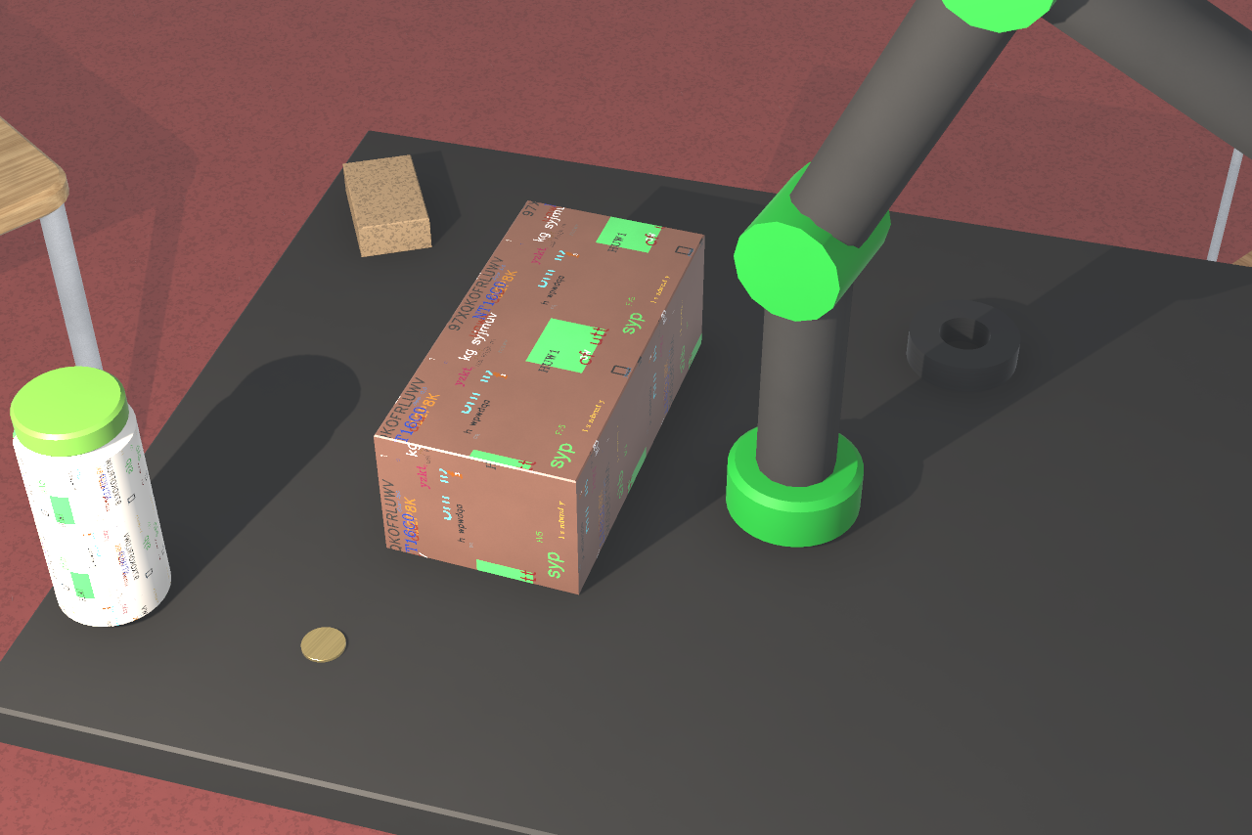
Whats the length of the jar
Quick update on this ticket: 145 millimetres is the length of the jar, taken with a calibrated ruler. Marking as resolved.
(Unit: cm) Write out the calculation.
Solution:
Real span ≈ 14.5 cm (as stated)
There's nothing to calculate: the length is 14.5 cm.
